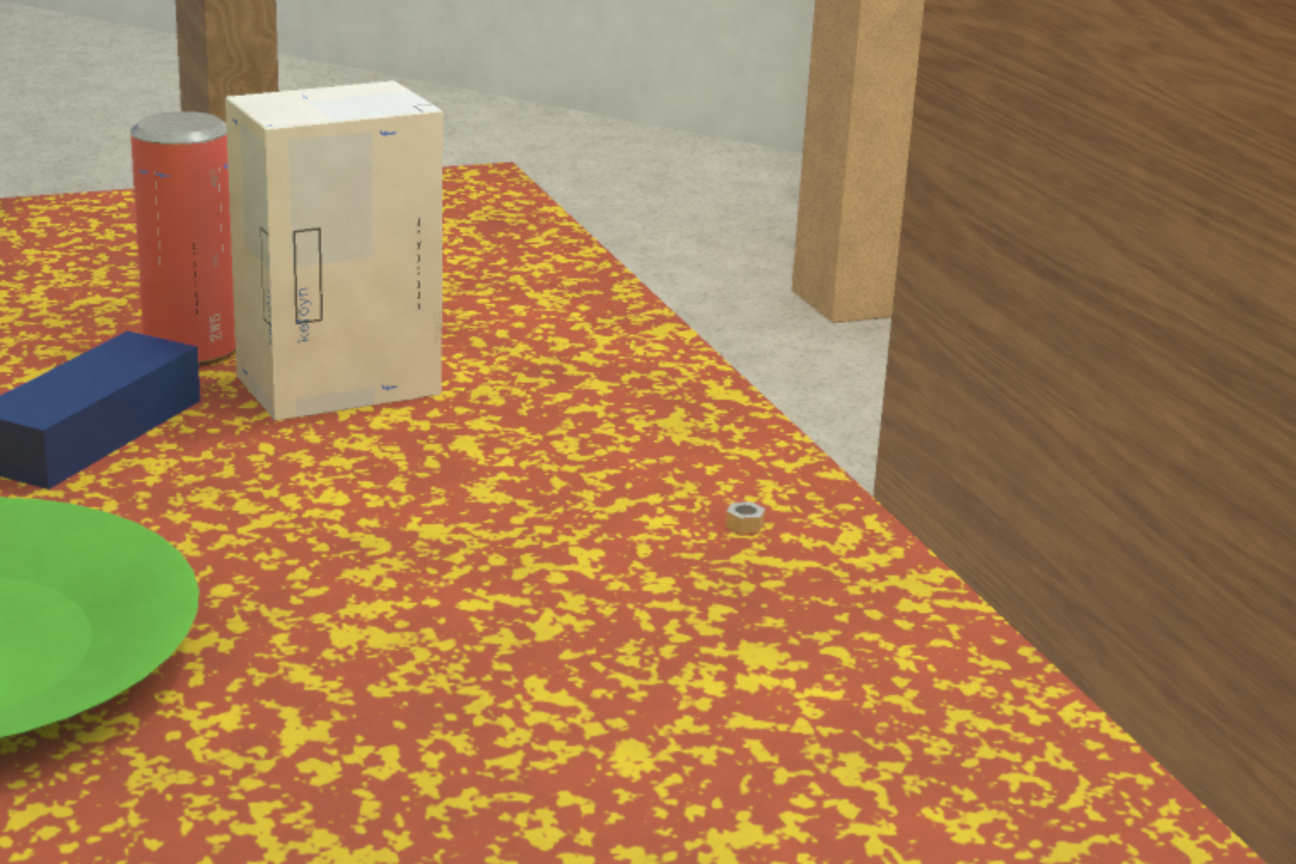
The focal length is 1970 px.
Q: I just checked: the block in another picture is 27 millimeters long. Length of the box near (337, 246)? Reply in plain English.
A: Somewhere around 168 millimeters.
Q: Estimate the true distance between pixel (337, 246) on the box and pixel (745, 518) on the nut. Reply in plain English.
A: Looks like 256 millimeters.
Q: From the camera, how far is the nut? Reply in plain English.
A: 918 millimeters.
